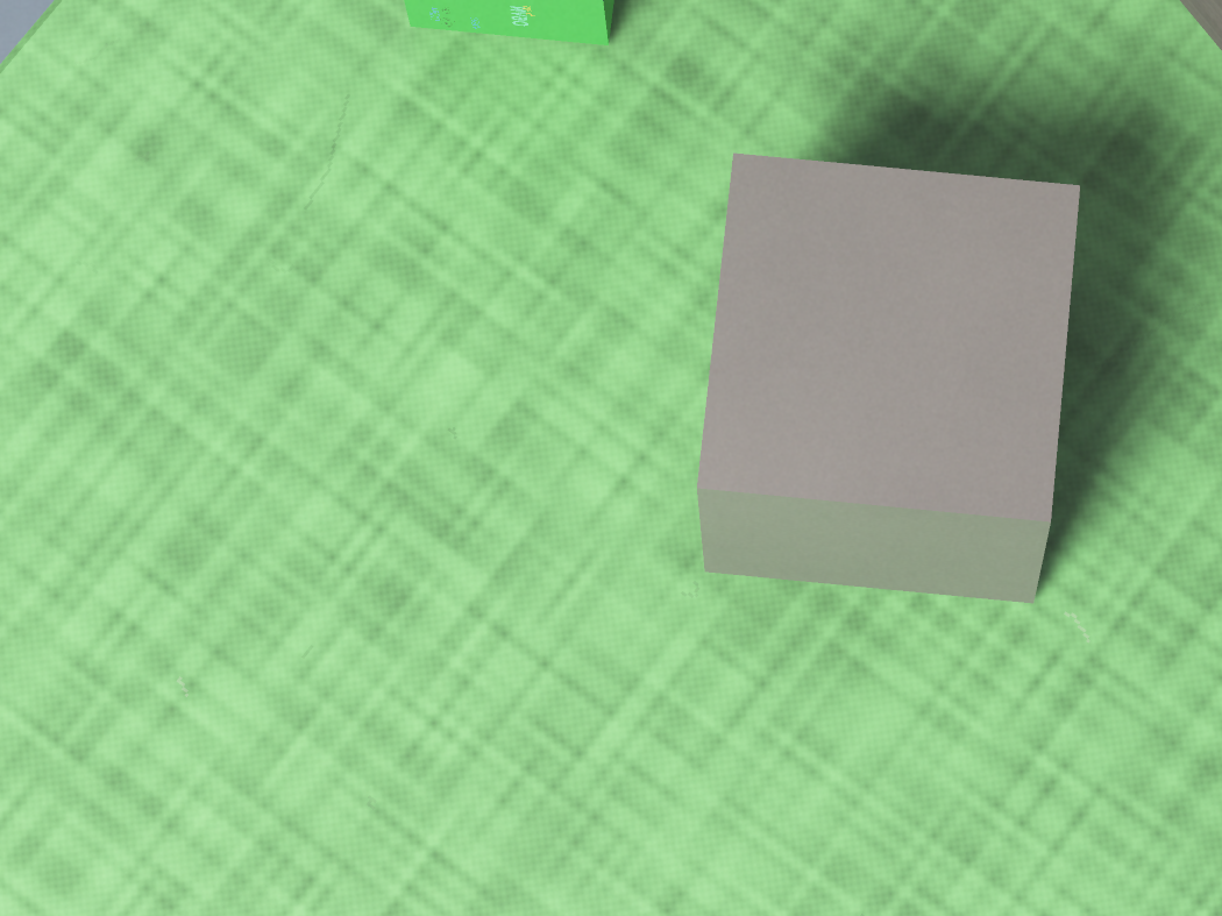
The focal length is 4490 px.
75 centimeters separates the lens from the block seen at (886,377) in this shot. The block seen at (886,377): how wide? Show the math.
Depth = 75.0 cm (from the question)
Edge pixels: (711, 361), (1061, 394)
Span in the image = √((1061 − 711)² + (394 − 361)²) = 352 px
Real span = depth × span in the image / focal length = 75.0 × 352 / 4490 = 5.9 cm
